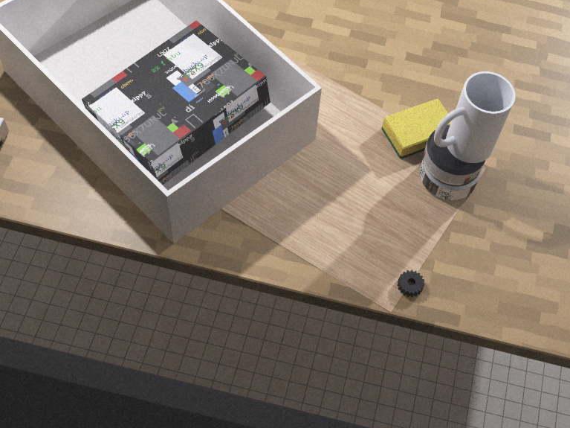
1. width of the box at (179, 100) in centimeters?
20.4 cm
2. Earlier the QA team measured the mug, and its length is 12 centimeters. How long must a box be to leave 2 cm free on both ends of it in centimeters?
16 cm
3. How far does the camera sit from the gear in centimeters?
110.1 cm
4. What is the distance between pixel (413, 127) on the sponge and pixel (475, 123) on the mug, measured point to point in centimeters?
15.5 cm
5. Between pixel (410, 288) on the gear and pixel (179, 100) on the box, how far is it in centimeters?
38 cm
